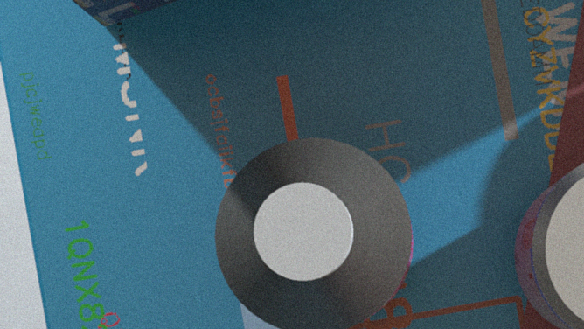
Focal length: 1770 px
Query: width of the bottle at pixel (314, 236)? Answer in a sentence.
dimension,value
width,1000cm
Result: It looks closer to 6.5cm, so I'd double-check that 1000cm.
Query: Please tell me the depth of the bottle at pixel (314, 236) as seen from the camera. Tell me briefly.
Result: Depth: 54.2cm.
